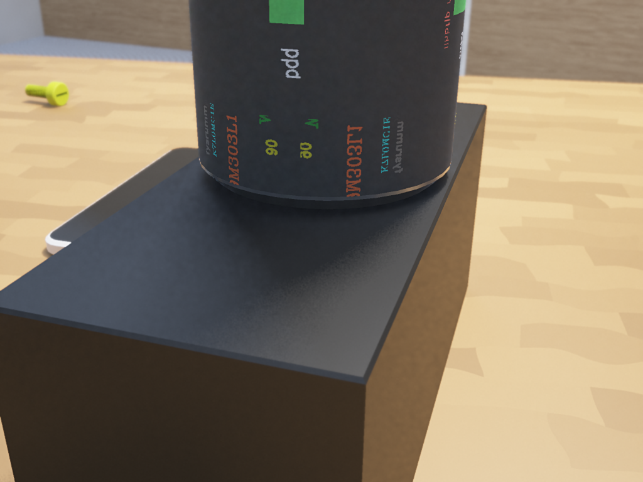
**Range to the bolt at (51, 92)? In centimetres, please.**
58.3

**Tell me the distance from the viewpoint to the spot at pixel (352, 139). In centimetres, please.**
17.6

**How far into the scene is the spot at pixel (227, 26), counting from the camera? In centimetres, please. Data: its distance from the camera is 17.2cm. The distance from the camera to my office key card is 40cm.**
17.2

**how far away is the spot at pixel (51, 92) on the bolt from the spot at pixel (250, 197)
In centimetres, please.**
45

